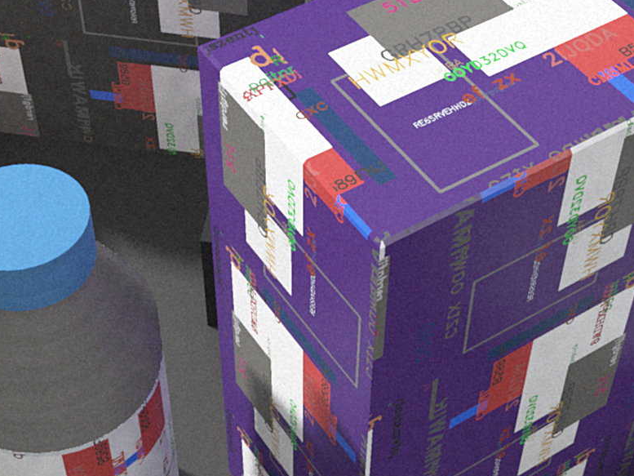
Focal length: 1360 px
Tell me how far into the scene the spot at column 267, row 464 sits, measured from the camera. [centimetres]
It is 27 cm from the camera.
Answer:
27 cm.
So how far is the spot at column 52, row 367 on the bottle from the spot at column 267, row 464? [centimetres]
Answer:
6.1 cm.
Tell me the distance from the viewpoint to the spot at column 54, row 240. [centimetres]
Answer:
21.6 cm.
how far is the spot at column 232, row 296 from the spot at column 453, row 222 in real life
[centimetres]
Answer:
6.8 cm.
